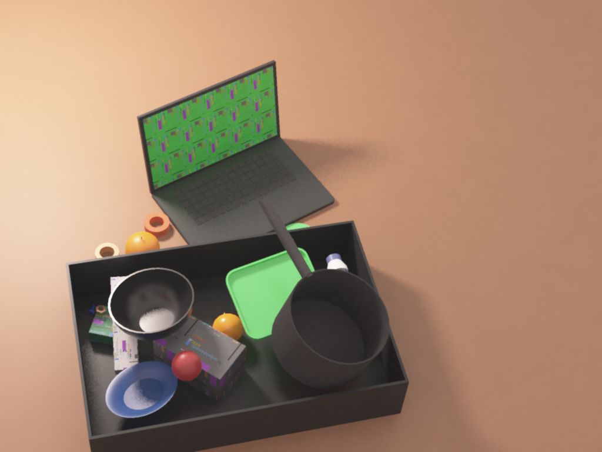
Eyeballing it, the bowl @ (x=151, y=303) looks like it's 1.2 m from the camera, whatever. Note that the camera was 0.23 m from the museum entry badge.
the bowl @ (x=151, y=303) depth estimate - 2.17 m
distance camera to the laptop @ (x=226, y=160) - 2.53 m
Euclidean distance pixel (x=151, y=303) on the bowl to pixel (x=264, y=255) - 0.28 m
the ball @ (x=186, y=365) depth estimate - 2.04 m
